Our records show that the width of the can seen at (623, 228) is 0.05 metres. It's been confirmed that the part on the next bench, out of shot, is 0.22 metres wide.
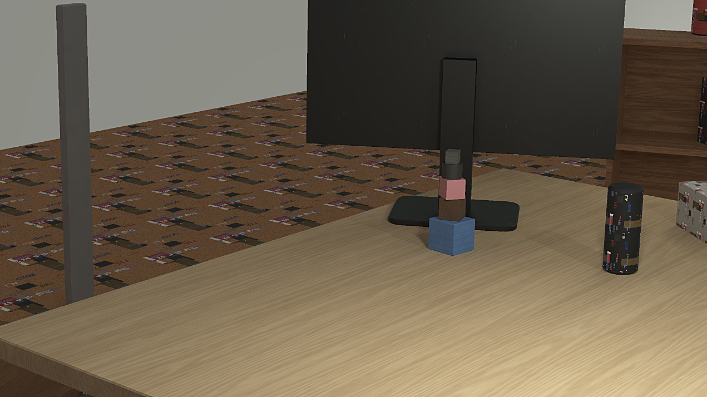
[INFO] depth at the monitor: 2.18 metres
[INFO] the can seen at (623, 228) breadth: 0.05 metres
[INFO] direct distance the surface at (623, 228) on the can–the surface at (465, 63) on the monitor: 0.4 metres
